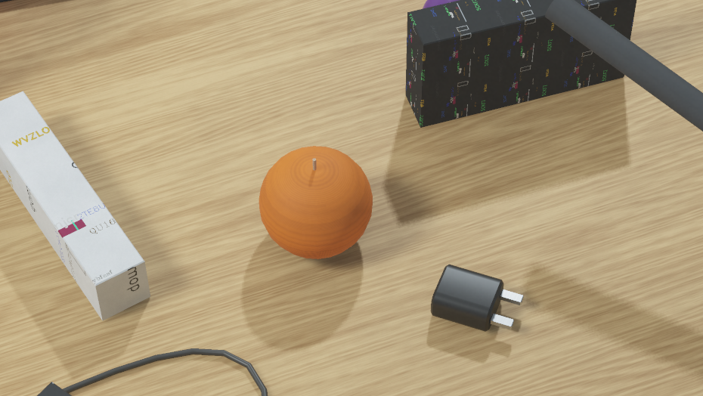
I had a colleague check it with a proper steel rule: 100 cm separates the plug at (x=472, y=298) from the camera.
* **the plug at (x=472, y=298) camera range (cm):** 100
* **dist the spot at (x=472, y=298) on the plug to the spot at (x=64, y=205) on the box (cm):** 24
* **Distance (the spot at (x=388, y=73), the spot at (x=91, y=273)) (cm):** 25
